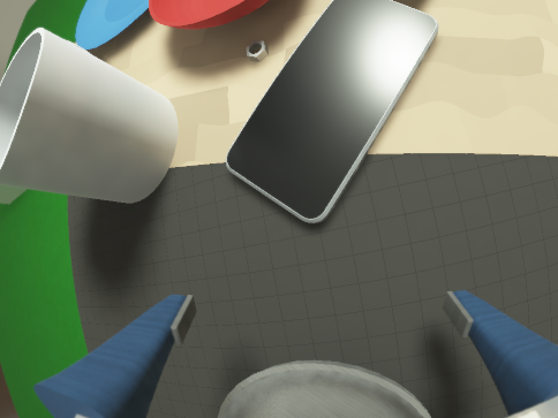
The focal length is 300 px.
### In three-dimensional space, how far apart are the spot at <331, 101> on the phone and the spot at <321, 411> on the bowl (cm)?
Approximately 17.5 cm

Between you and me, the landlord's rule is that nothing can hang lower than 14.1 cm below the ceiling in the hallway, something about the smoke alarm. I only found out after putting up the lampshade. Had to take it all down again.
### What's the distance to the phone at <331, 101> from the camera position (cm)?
Approximately 15.2 cm

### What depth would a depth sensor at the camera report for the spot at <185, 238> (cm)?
Approximately 18.8 cm

